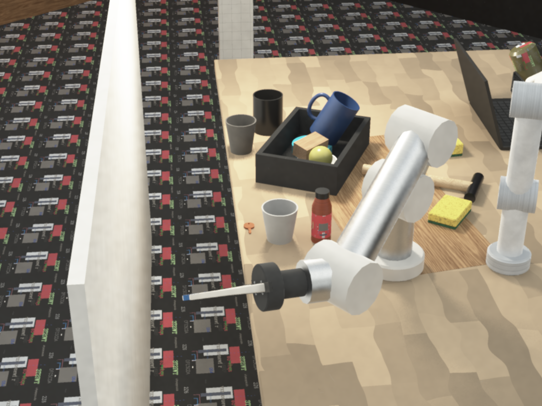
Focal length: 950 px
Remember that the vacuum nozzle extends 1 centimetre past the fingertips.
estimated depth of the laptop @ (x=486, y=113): 246 centimetres
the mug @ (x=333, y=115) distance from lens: 233 centimetres
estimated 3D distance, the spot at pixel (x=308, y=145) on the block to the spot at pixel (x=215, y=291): 85 centimetres
